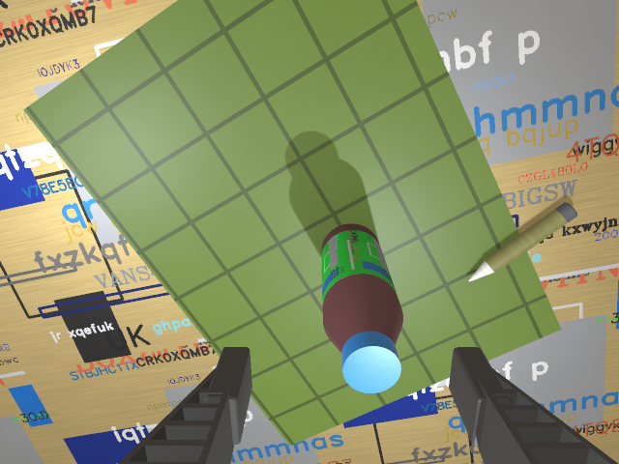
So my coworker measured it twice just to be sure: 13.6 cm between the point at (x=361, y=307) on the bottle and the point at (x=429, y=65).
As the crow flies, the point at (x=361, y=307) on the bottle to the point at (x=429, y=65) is 13.6 cm.
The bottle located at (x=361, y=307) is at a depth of 18.2 cm.
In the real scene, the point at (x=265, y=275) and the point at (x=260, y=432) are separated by 13.2 cm, point to point.
